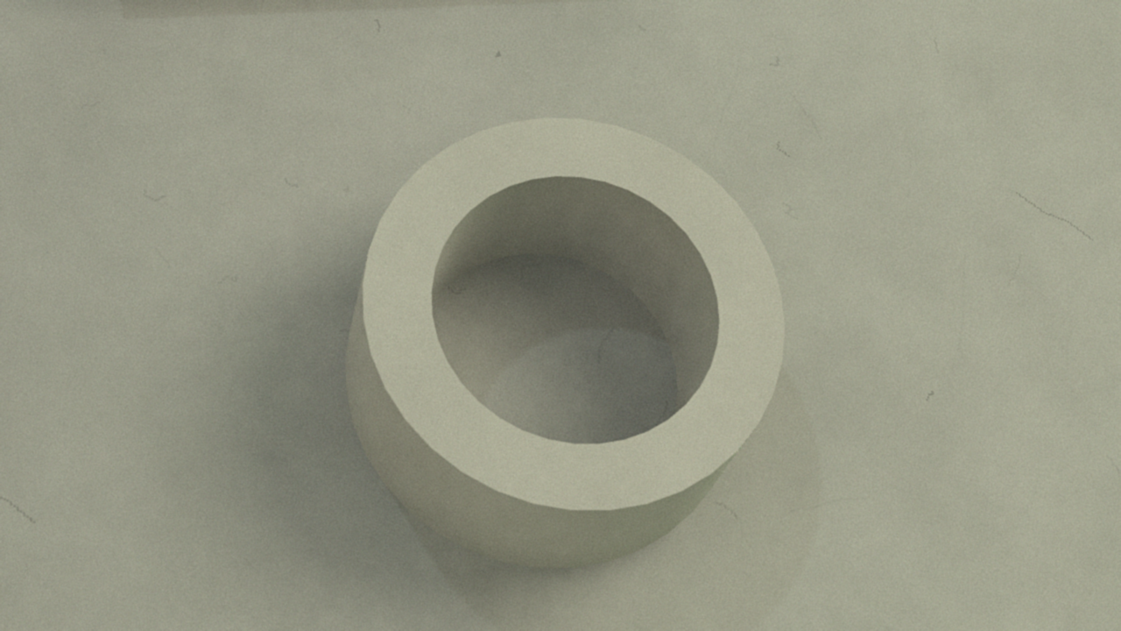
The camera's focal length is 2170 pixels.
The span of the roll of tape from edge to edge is 11 cm.
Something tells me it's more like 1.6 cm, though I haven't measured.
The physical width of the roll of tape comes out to 11 cm.
